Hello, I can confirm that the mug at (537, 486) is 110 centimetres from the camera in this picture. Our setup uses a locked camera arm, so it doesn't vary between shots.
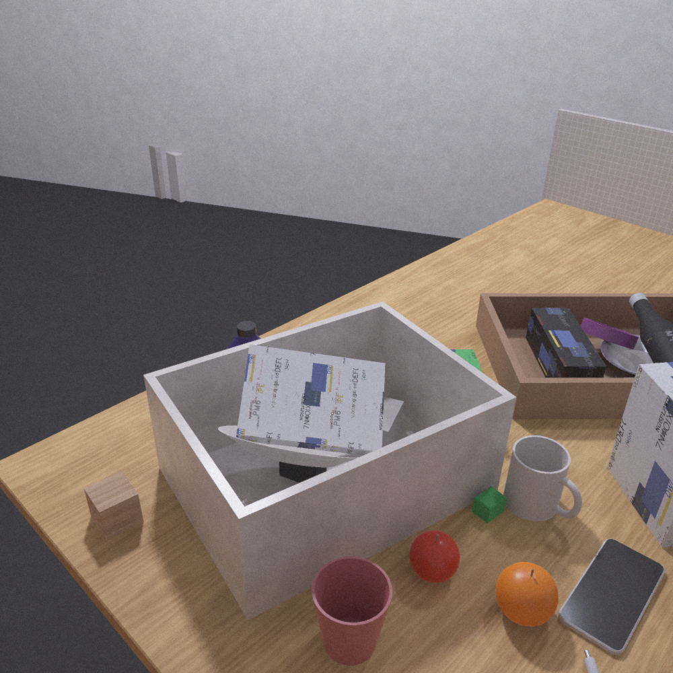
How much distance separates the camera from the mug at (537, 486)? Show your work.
Distance ≈ 110.0 cm (your figure)
So the depth is 110.0 cm.
